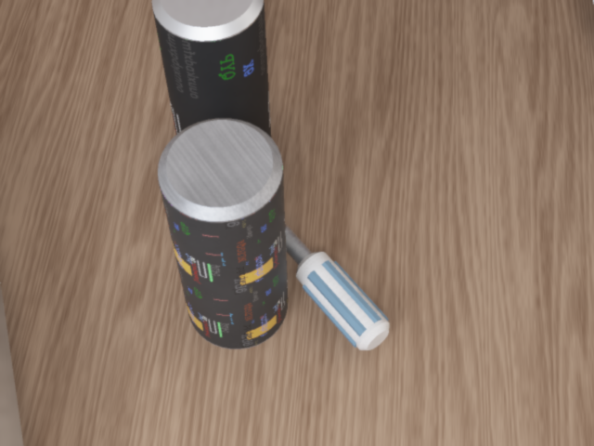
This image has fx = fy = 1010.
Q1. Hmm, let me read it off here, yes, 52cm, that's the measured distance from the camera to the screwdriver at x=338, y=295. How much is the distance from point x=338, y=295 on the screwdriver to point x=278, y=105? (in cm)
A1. 14.5 cm

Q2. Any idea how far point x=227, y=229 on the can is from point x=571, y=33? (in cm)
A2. 32 cm

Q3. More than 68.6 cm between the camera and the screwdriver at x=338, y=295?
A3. No

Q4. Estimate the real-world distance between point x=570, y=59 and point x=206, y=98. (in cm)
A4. 25.1 cm

